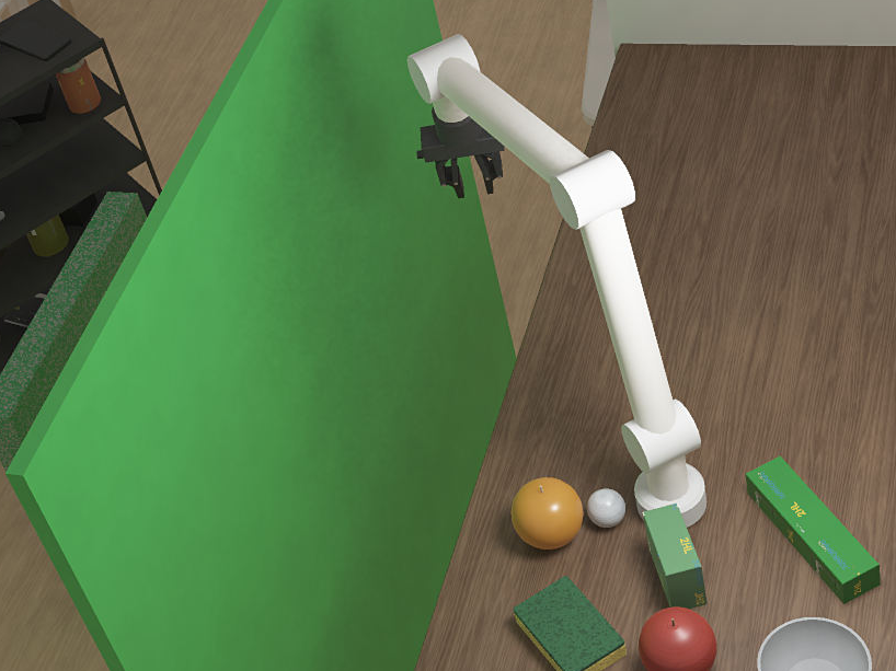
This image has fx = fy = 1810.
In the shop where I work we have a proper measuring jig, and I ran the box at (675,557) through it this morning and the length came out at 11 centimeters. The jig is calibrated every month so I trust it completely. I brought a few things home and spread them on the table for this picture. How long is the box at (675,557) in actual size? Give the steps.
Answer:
Physical size = 11.0 cm (from the question)
No estimate is needed, so the answer is 11.0 cm.
